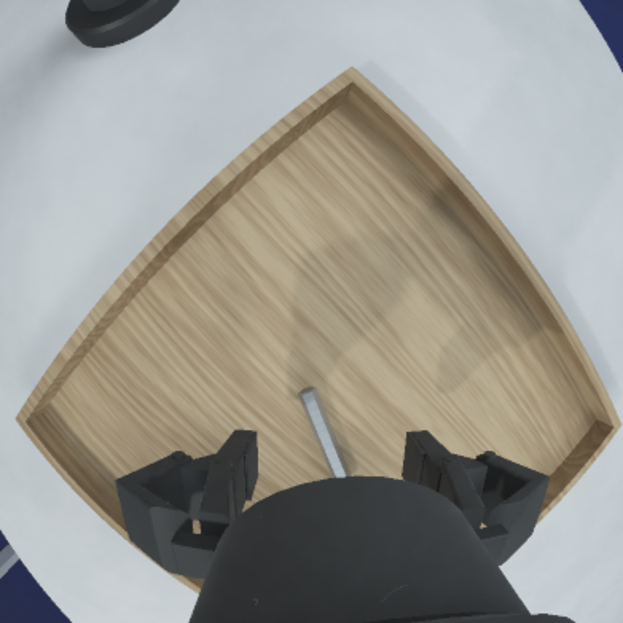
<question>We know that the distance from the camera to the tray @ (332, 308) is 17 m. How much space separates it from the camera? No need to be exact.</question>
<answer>That 17 m doesn't fit this picture. I'd estimate 17 centimetres.</answer>
